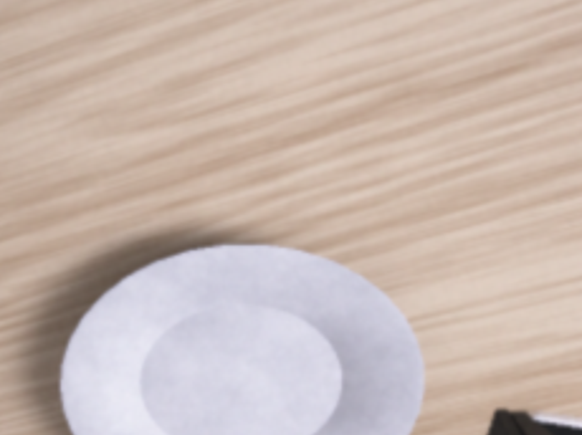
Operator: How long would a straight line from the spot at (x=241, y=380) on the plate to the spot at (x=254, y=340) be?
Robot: 0.032 metres.
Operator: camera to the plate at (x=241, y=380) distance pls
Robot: 0.447 metres.
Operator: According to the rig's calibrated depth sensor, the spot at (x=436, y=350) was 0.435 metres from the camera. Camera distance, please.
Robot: 0.435 metres.
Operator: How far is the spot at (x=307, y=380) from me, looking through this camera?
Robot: 0.433 metres.
